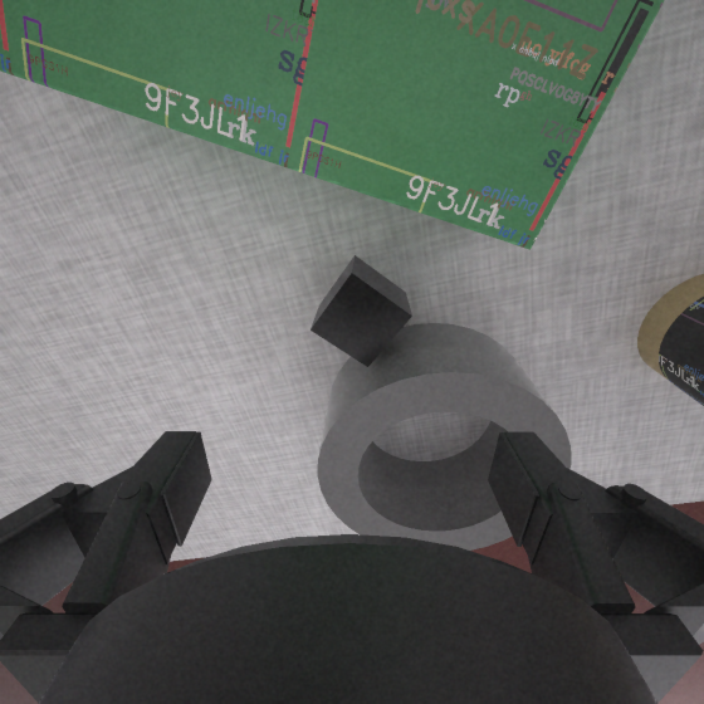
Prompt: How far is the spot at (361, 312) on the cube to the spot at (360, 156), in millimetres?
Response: 59

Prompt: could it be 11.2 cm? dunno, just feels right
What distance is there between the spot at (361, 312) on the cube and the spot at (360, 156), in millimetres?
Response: 59

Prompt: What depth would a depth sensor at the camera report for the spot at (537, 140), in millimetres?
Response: 98

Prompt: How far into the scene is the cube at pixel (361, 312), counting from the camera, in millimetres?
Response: 145

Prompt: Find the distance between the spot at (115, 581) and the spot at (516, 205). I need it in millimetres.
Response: 132

